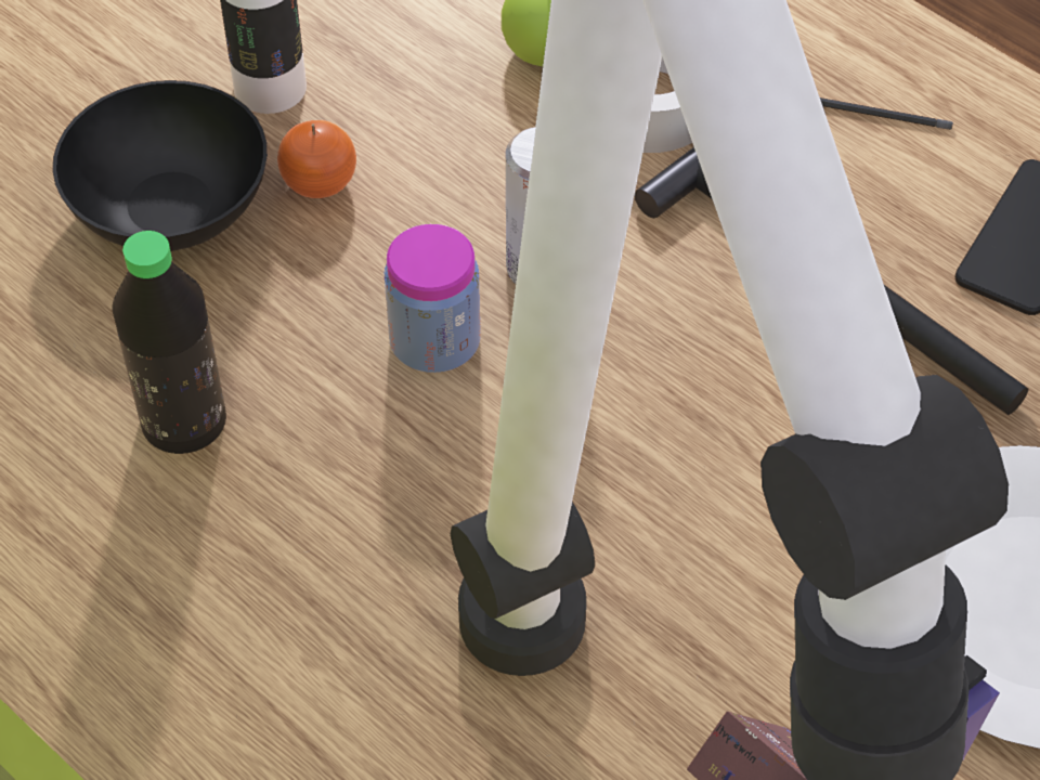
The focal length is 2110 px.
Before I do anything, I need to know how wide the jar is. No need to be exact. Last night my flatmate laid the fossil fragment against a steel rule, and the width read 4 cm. Around 7 cm across.
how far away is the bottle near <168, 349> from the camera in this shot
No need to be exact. It's roughly 142 cm from the lens.
